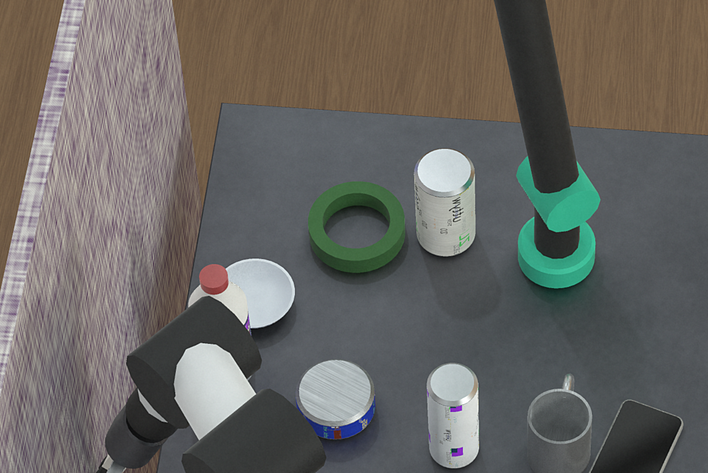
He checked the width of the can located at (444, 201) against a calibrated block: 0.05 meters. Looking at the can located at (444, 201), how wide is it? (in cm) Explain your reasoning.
Actual span ≈ 5.0 cm (as stated)
There's nothing to calculate: the width is 5.0 cm.
